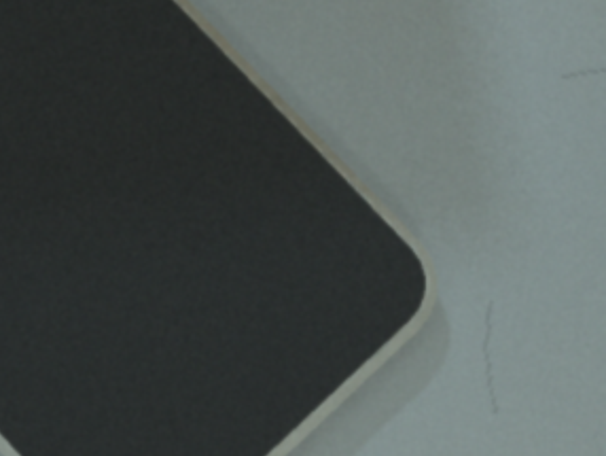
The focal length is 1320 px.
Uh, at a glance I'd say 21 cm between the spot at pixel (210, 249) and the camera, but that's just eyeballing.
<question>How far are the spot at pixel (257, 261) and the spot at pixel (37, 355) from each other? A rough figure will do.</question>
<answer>4 cm</answer>
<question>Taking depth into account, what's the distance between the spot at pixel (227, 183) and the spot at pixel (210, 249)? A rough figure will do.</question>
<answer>1 cm</answer>
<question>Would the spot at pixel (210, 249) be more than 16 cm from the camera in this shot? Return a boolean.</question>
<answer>true</answer>
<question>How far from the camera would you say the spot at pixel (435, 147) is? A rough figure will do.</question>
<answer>22 cm</answer>
